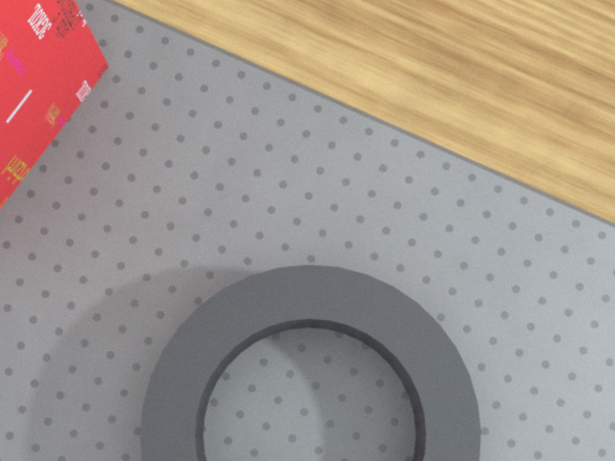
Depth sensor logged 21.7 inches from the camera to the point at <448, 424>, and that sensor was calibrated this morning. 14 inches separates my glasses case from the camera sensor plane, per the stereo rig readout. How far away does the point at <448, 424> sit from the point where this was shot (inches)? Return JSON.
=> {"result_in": 21.7}
